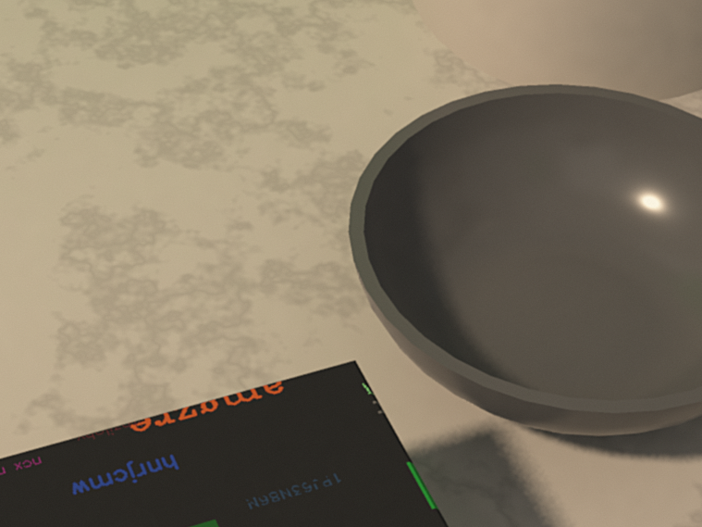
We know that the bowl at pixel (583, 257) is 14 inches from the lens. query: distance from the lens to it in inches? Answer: 14
